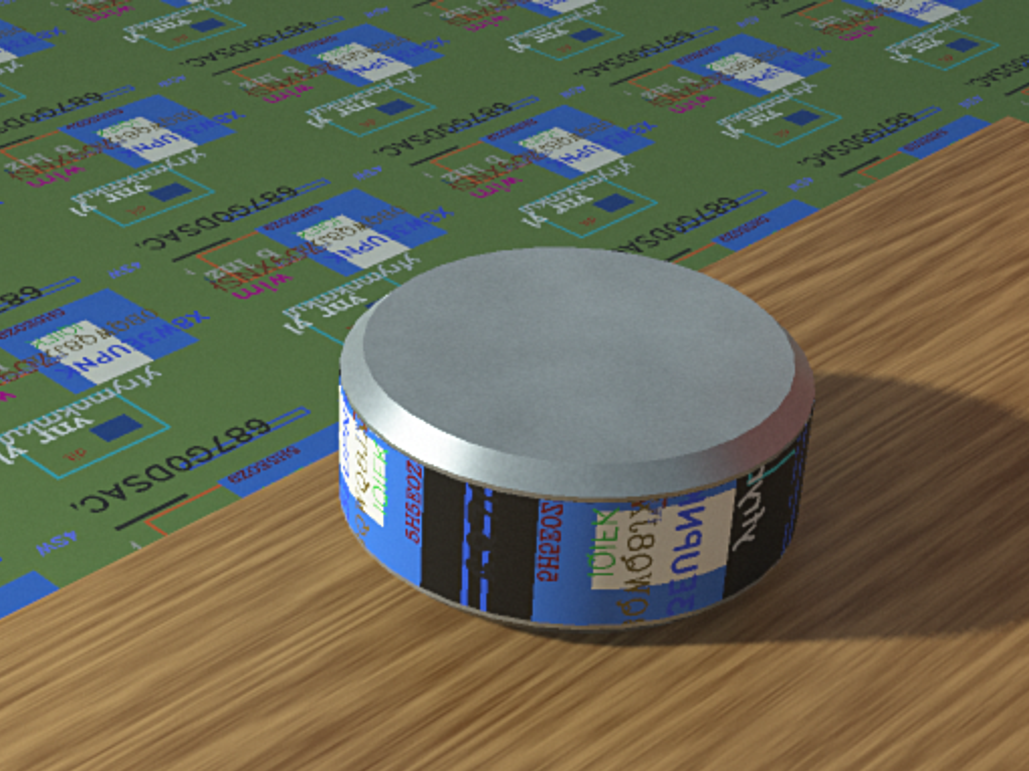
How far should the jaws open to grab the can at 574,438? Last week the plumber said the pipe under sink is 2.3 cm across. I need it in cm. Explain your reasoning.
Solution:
Depth ≈ 37.7 cm
Edge pixels: (339, 441), (808, 441)
Size in pixels = 808 − 339 = 469 px
Focal length ≈ 2170 px
Physical size = depth × size in pixels ÷ focal length = 37.7 × 469 ÷ 2170 = 8.1 cm
